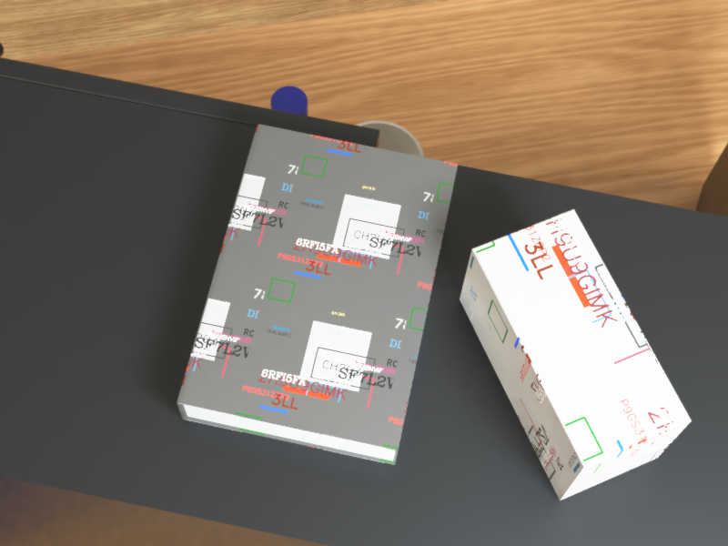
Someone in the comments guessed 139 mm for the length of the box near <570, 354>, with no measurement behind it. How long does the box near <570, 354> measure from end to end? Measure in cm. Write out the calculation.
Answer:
Depth ≈ 68.7 cm
Edges: (512, 233), (630, 469)
Apparent size = √((630 - 512)² + (469 - 233)²) = 264 px
Focal length ≈ 1240 px
Physical size = depth × apparent size / focal length = 68.7 × 264 / 1240 = 14.6 cm
